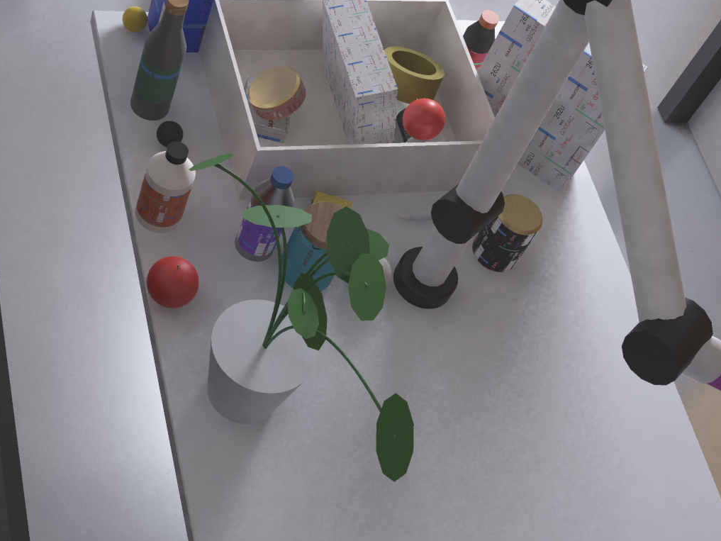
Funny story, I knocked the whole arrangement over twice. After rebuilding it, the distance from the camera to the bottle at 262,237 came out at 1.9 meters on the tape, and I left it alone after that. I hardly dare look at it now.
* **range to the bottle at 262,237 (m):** 1.9
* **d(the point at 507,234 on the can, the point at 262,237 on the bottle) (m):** 0.4
